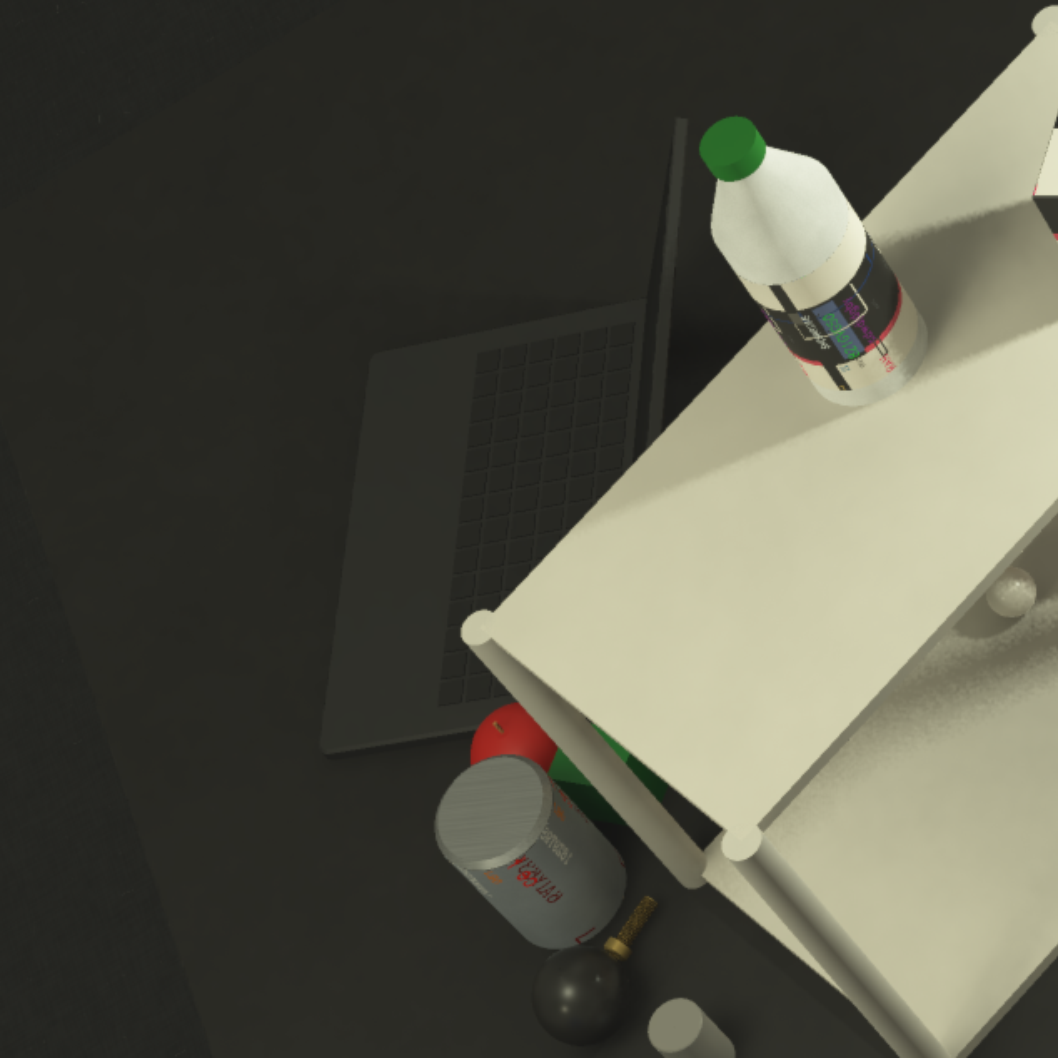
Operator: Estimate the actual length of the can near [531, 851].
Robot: 0.13 metres
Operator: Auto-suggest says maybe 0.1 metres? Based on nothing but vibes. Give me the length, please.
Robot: 0.13 metres
